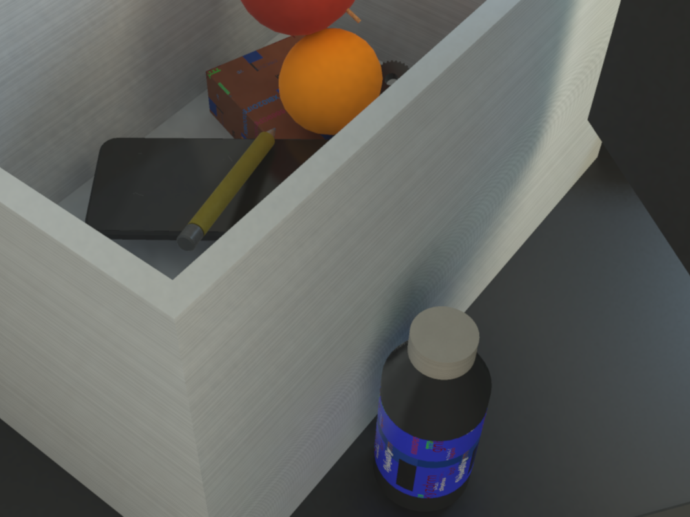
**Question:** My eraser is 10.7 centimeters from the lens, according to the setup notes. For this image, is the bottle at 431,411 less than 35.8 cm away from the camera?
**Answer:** no

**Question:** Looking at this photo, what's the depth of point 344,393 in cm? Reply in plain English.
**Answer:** It's about 48.3 cm away.

